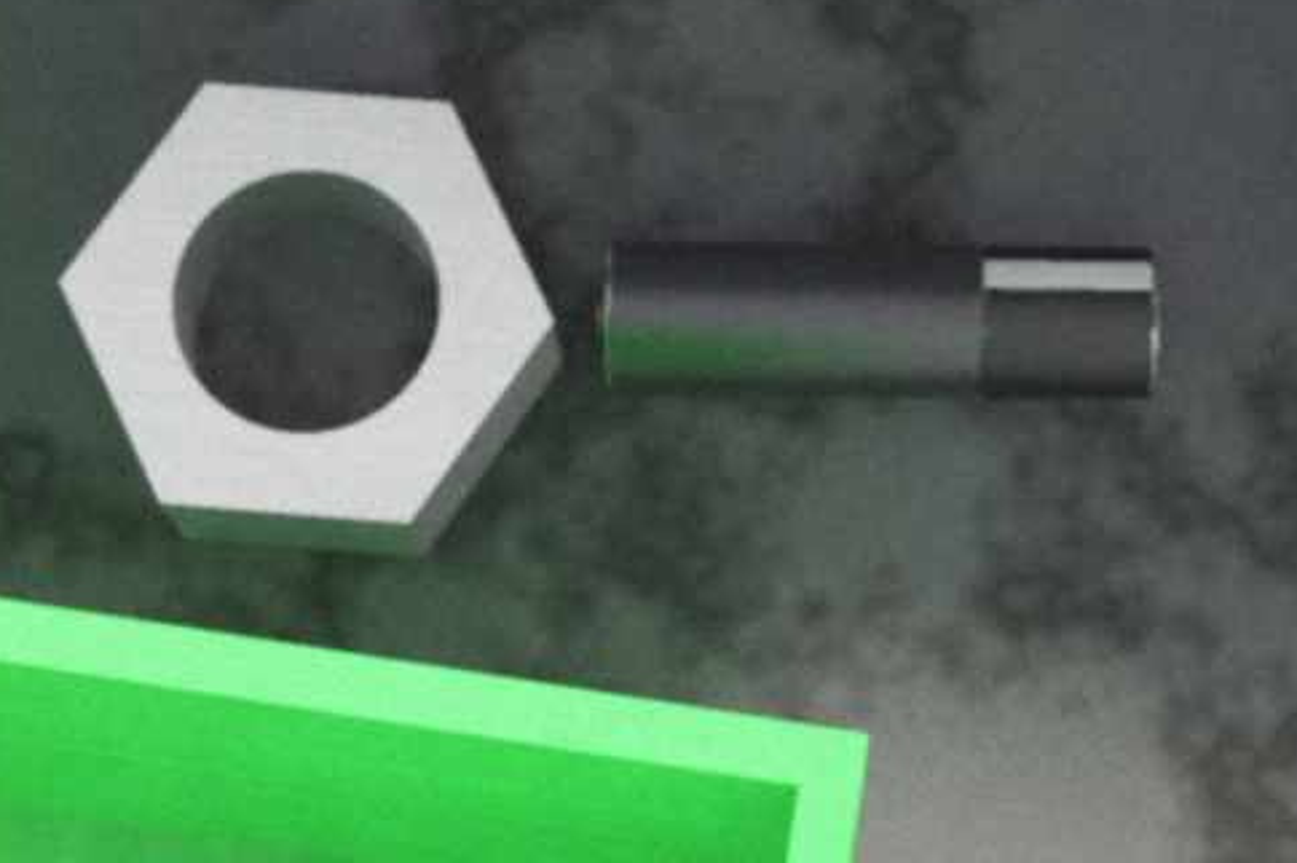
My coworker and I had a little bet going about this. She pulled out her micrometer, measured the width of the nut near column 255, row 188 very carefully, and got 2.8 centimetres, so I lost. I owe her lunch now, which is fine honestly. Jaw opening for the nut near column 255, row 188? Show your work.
Actual size = 2.8 cm, as given
So the width is 2.8 cm.
